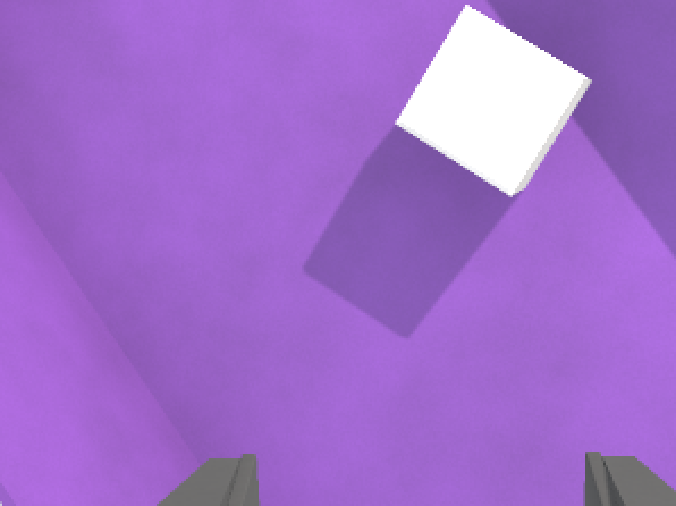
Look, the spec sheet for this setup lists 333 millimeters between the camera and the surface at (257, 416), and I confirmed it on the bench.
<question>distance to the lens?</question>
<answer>333 millimeters</answer>
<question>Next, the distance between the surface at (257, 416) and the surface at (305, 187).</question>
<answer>~68 millimeters</answer>
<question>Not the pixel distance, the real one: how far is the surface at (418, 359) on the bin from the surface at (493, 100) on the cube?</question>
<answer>~83 millimeters</answer>
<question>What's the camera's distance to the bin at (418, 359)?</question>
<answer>~318 millimeters</answer>
